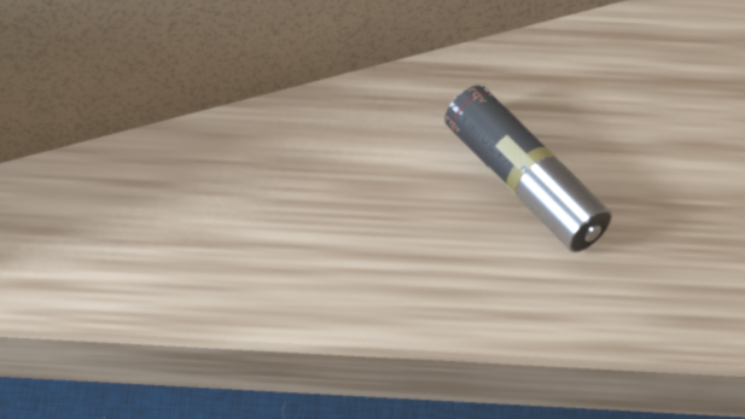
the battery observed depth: 63.6 centimeters
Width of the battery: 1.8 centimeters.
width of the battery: 1.8 centimeters
